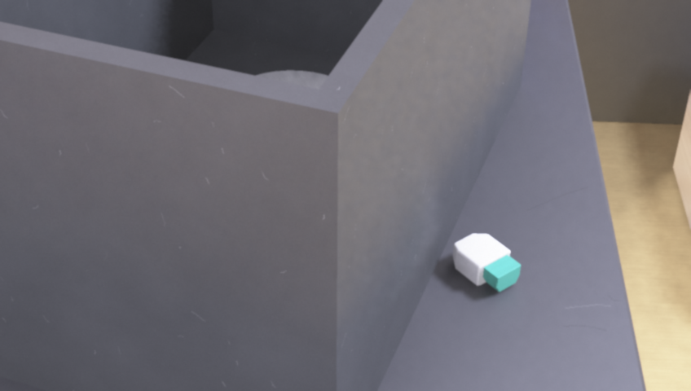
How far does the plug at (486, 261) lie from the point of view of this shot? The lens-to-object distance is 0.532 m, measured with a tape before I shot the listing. 0.532 m.
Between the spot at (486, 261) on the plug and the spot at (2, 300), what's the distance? ~0.213 m.
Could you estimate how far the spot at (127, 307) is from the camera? ~0.434 m.
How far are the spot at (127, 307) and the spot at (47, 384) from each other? ~0.074 m.
